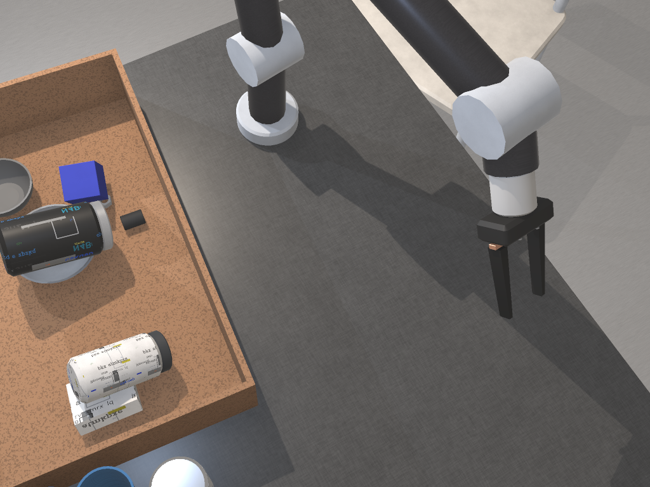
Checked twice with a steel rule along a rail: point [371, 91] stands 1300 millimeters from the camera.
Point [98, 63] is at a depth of 1168 millimeters.
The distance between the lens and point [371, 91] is 1300 millimeters.
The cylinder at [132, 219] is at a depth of 1144 millimeters.
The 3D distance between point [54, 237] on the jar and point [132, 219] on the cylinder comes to 144 millimeters.
